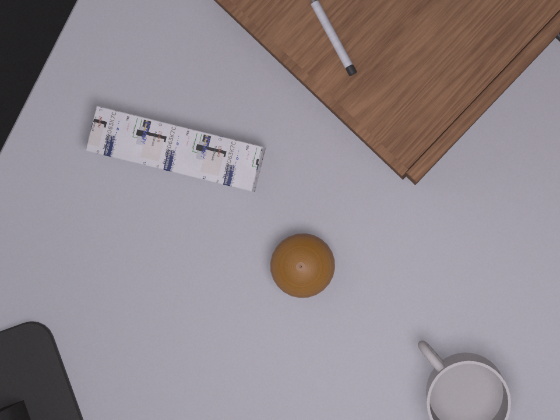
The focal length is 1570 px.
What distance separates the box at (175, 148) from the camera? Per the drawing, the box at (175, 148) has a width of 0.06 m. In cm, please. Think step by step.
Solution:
Physical size ≈ 6.0 cm, as given
Endpoints: (170, 171), (181, 126)
Apparent size = √((181 − 170)² + (171 − 126)²) = 46 px
Distance from the camera = focal length × physical size / apparent size = 1570 × 6.0 / 46 = 204.8 cm
